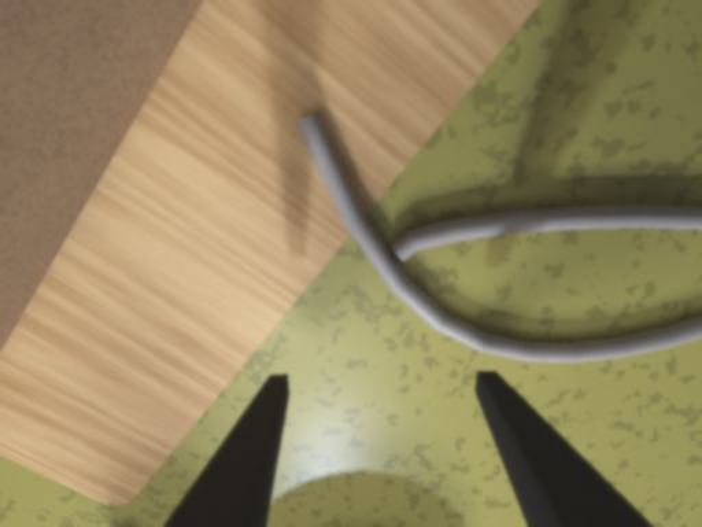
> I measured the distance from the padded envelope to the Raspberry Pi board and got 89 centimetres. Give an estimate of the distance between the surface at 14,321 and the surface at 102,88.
8.8 centimetres.
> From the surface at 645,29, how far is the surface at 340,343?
11.2 centimetres.
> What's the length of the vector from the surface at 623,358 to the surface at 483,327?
4.6 centimetres.
